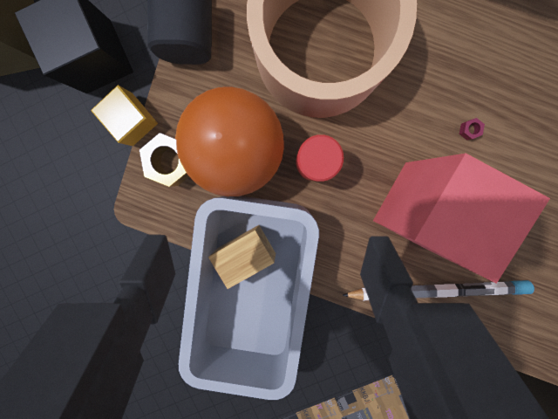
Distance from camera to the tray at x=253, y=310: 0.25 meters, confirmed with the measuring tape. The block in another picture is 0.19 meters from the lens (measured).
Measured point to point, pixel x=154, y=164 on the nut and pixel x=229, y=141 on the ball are 0.1 meters apart.
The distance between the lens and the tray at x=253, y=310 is 0.25 meters.
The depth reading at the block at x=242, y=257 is 0.22 meters.
